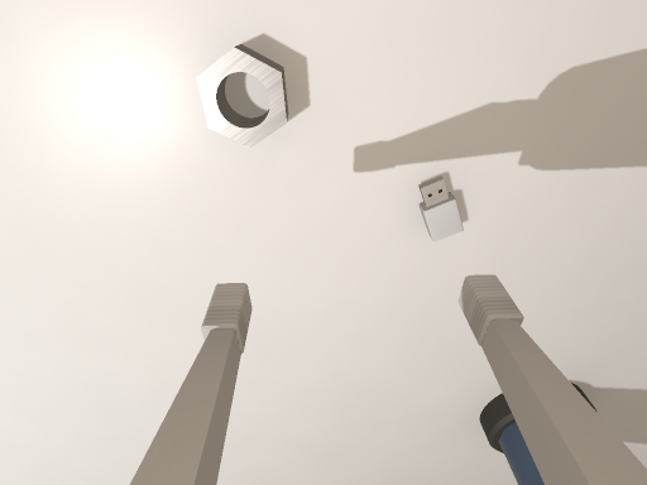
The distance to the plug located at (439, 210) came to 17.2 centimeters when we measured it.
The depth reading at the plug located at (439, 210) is 17.2 centimeters.
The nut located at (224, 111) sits 13.8 centimeters from the camera.
